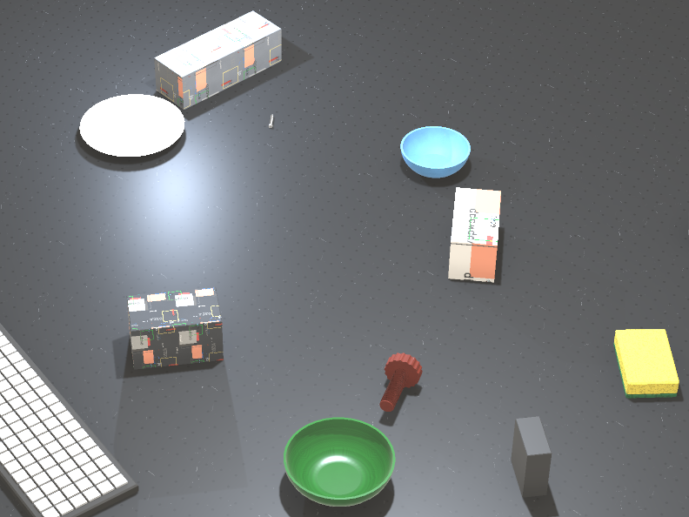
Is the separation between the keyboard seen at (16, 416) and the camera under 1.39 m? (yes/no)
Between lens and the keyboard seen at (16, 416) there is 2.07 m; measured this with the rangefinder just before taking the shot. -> no
